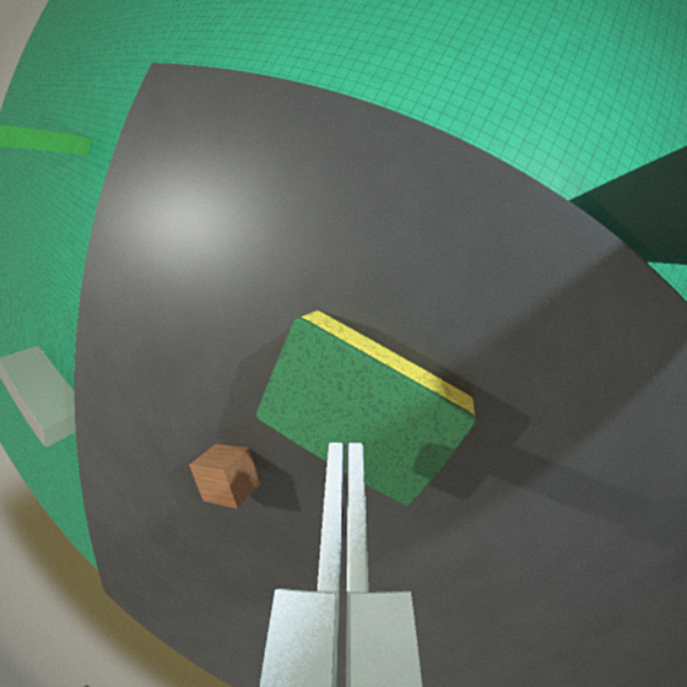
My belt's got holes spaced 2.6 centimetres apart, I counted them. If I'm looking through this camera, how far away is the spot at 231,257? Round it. 20 centimetres
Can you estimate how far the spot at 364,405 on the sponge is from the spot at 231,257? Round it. 12 centimetres
